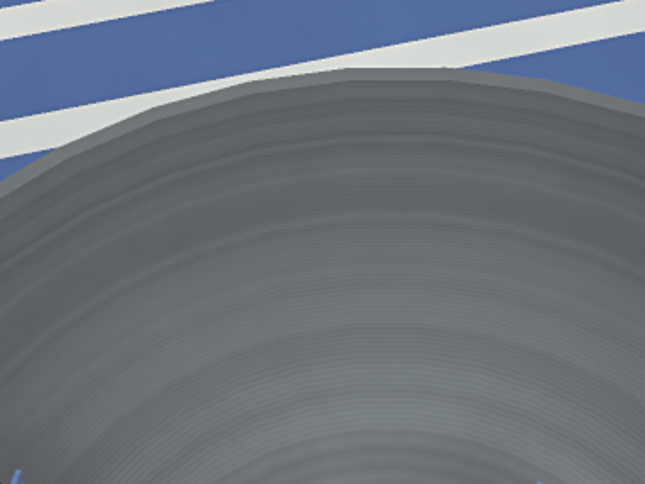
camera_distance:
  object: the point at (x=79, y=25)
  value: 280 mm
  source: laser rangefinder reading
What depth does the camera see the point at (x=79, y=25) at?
280 mm
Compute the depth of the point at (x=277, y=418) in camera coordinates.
About 206 mm
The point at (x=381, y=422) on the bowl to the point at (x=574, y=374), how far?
About 37 mm
